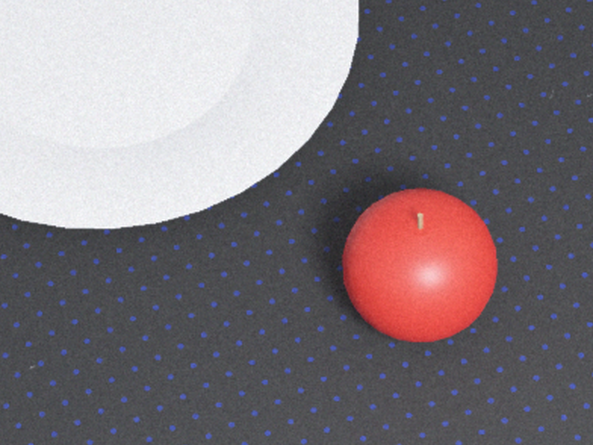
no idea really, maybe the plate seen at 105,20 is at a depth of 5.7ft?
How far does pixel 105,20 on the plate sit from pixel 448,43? Somewhere around 0.6ft.
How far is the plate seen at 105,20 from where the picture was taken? It's about 7.3ft away.
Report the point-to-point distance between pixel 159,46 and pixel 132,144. Just about 0.2ft.
